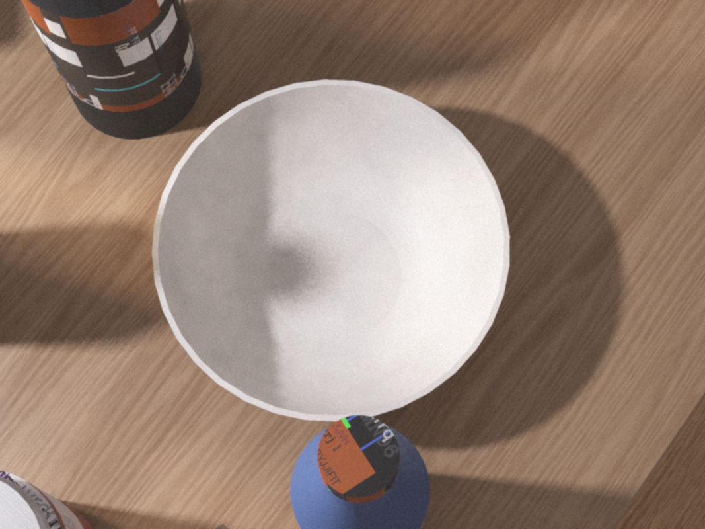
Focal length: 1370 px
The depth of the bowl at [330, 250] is 0.759 meters.
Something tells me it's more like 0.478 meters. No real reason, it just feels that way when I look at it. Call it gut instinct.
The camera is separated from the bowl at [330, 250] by 0.759 meters.
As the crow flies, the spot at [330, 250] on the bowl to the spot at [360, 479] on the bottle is 0.277 meters.
